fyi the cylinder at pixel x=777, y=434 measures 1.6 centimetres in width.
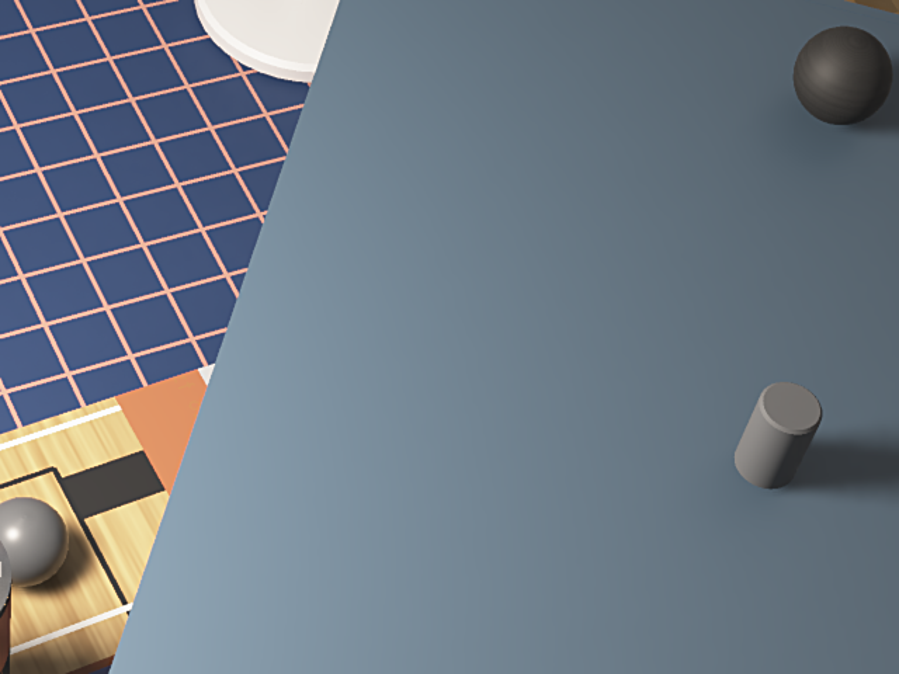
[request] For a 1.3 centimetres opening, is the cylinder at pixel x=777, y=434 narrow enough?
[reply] nope
